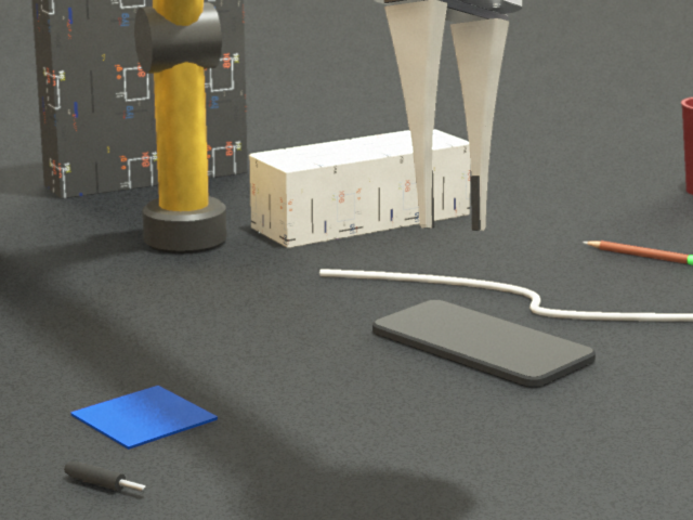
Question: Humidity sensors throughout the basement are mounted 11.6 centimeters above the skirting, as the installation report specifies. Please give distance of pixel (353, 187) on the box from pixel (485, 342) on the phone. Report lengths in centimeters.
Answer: 30.3

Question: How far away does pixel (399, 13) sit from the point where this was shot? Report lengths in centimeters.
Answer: 84.2

